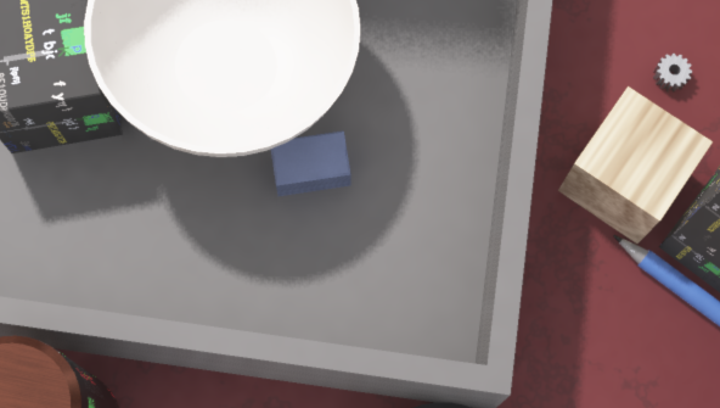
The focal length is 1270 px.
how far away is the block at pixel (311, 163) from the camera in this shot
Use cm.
70.7
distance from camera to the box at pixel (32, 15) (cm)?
67.9
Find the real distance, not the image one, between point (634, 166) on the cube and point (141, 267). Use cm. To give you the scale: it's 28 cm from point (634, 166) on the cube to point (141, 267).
28
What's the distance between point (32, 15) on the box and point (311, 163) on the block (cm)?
17.2
